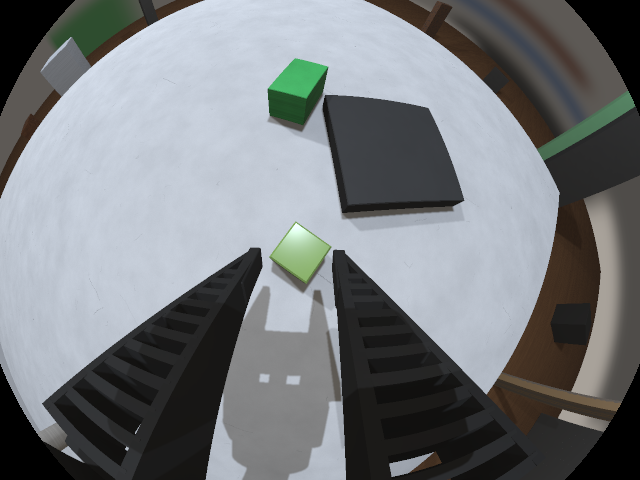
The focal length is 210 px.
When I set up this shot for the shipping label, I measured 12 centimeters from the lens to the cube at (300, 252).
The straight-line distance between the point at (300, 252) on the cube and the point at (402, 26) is 49 centimeters.
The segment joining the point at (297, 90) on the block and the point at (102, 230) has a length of 21 centimeters.
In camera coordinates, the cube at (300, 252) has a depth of 12 centimeters.
